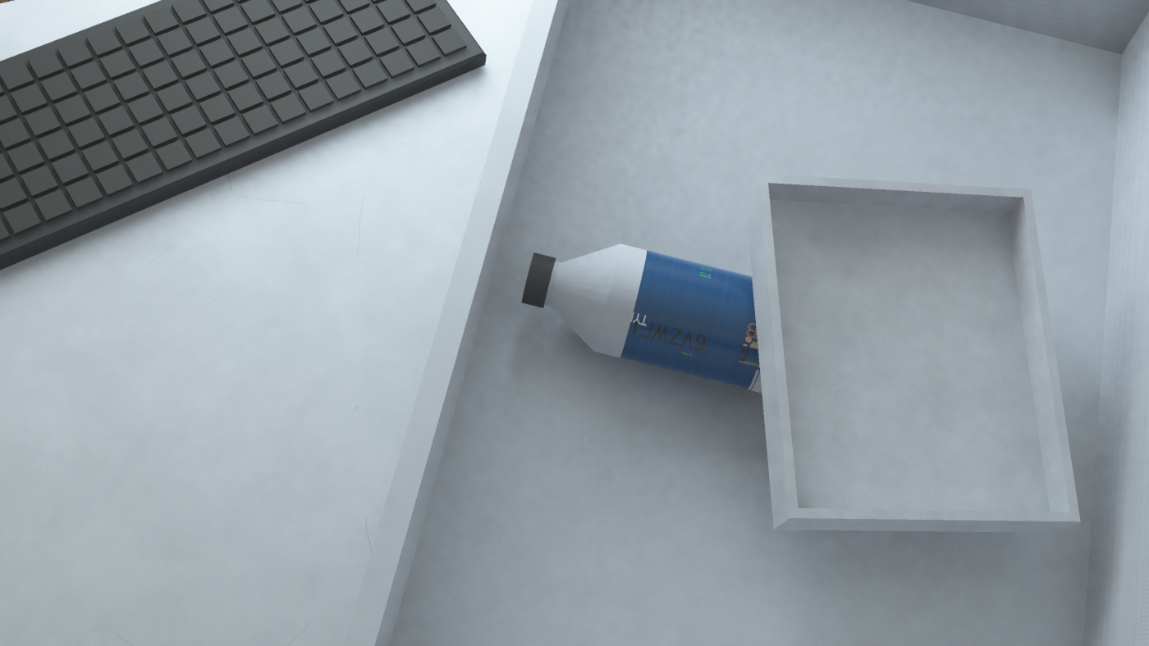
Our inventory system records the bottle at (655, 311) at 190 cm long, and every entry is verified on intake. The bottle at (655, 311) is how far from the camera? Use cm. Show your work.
190 cm can't be right, so I'll go by the picture.
Real size ≈ 13.4 cm
Edges: (527, 277), (756, 334)
Size in the image = √((756 - 527)² + (334 - 277)²) = 236 px
Focal length ≈ 1760 px
Depth = focal length × real size / size in the image = 1760 × 13.4 / 236 = 99.9 cm
